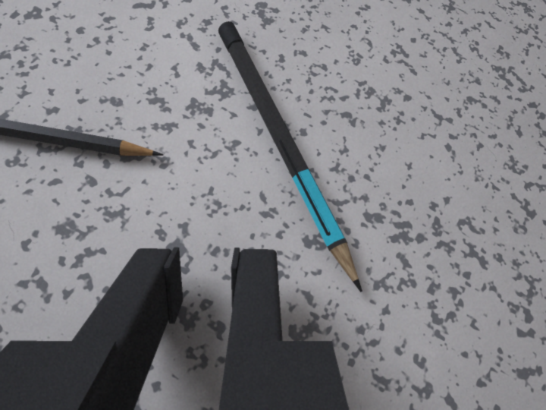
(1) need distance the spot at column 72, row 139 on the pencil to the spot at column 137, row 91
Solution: About 1.6 inches
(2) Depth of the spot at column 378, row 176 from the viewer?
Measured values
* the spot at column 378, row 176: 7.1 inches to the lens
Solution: 7.1 inches
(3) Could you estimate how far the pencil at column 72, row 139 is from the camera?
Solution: About 6.1 inches
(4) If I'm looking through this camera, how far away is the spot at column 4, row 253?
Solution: About 5.5 inches
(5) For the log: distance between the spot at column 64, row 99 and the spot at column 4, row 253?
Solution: About 2.9 inches
